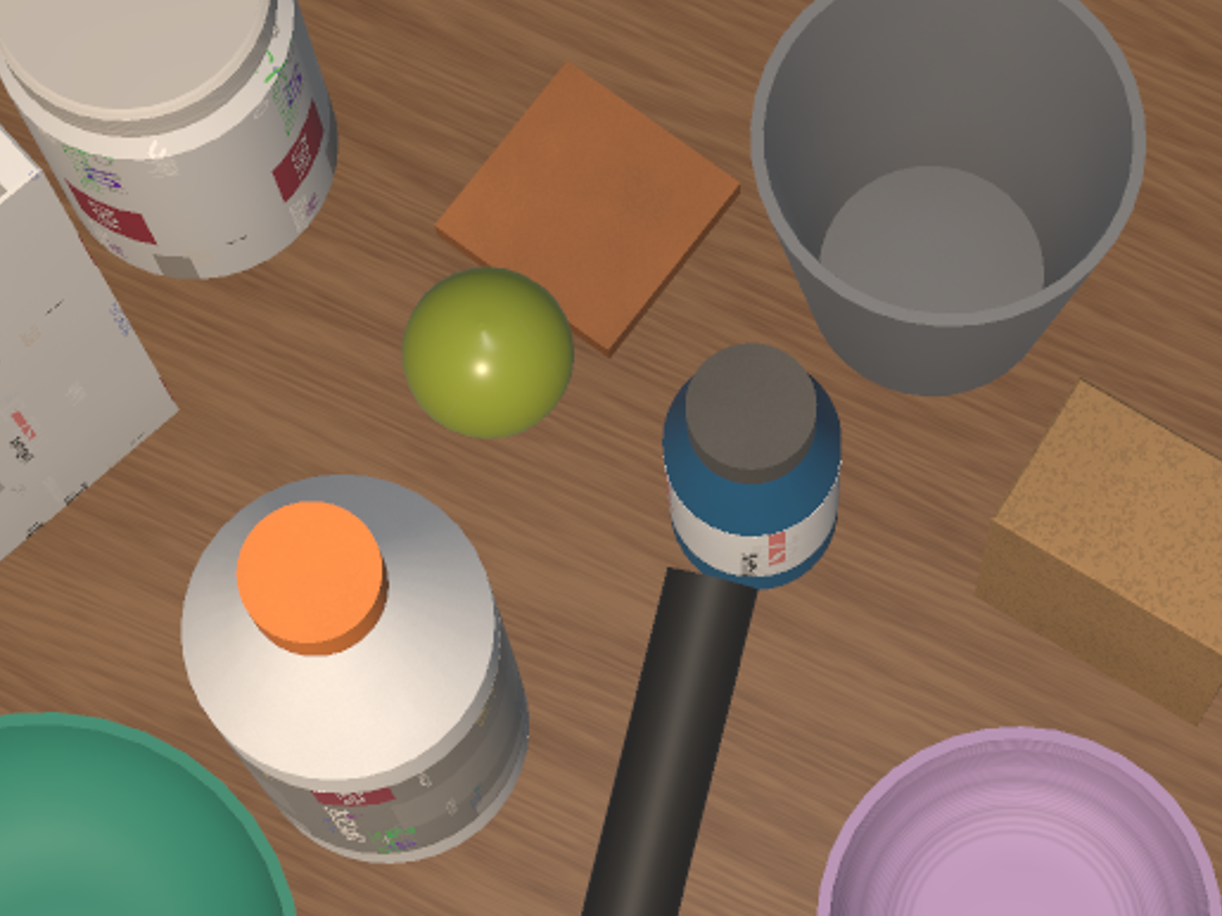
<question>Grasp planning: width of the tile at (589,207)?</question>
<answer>Around 5.6 centimeters across.</answer>
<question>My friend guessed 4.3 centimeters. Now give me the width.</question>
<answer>I'd say 5.6 centimeters.</answer>
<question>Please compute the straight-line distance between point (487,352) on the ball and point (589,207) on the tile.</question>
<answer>I get 6.4 centimeters.</answer>
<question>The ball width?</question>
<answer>Maybe 4.1 centimeters.</answer>
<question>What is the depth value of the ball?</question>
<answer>Around 89.3 centimeters.</answer>
